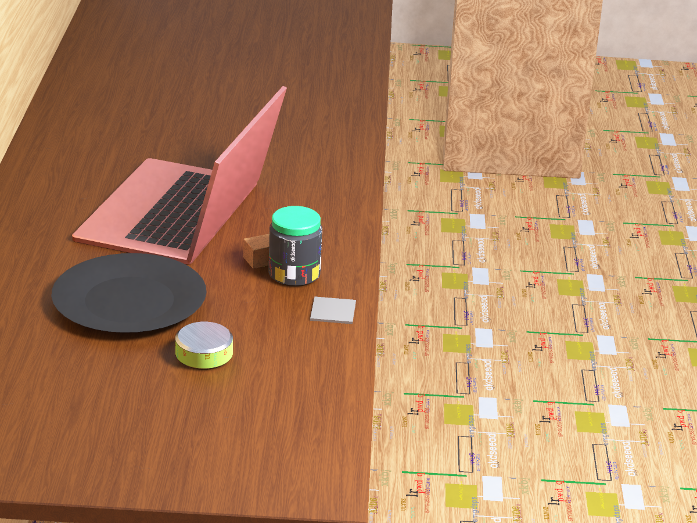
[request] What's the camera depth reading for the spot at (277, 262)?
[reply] approximately 8.7ft
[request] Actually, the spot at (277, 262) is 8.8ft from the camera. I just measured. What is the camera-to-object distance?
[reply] 8.8ft
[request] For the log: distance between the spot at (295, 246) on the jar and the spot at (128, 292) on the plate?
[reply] approximately 0.9ft
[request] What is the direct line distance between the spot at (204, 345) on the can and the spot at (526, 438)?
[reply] approximately 4.9ft
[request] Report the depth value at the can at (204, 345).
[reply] approximately 8.1ft
